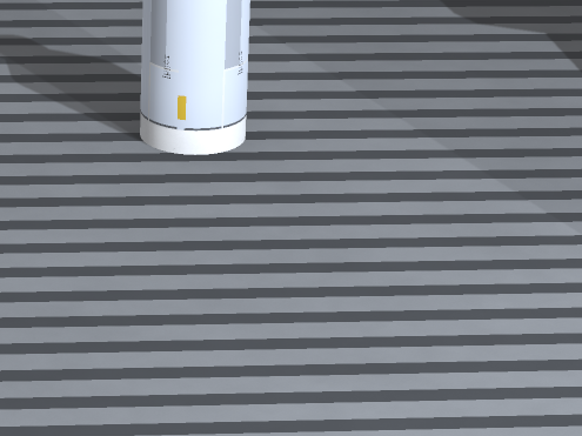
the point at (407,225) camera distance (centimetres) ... 217
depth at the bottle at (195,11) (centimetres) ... 222
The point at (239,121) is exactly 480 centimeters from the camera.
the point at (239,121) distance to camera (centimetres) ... 480
